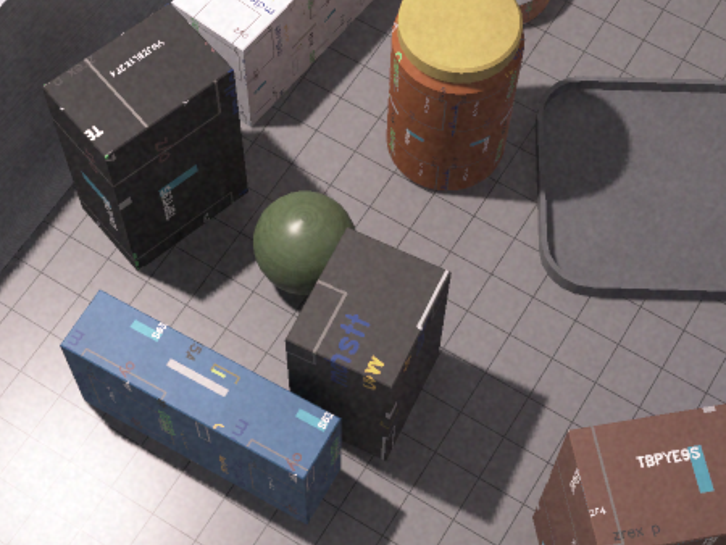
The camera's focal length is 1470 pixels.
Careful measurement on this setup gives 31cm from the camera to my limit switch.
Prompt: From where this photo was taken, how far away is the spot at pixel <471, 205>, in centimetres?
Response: Roughly 99.3cm

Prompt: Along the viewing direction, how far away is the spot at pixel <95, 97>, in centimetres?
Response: Roughly 85cm

